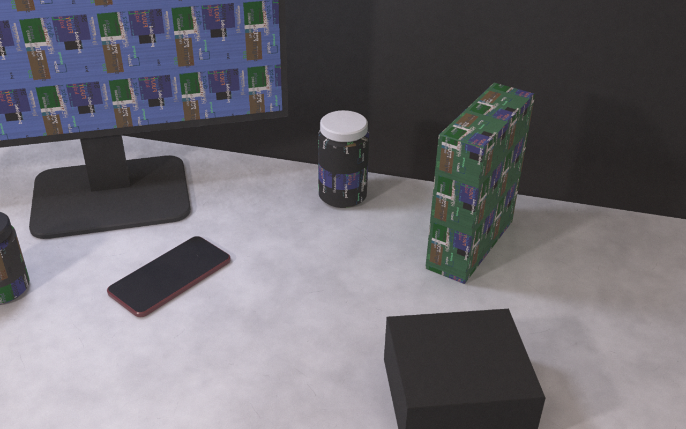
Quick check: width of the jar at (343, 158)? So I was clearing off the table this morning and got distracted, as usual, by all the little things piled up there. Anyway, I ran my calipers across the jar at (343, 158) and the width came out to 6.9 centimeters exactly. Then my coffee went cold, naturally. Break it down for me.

Physical span ≈ 6.9 cm (as stated)
So the width is 6.9 cm.
